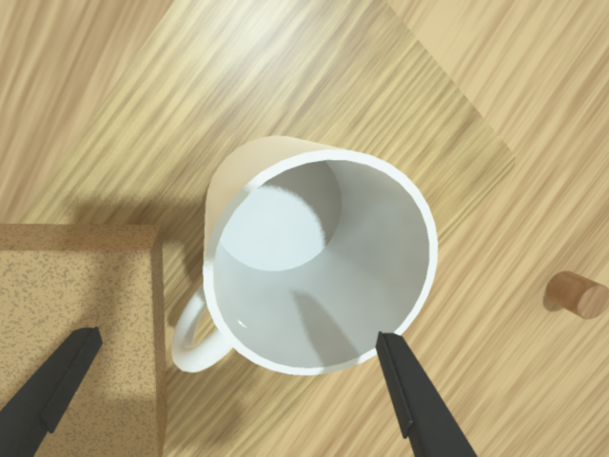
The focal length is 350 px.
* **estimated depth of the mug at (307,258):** 21.6 cm
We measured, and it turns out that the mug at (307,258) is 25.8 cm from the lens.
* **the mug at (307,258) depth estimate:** 25.8 cm
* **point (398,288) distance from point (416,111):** 13.8 cm
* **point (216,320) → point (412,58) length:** 20.9 cm
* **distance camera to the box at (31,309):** 17.5 cm
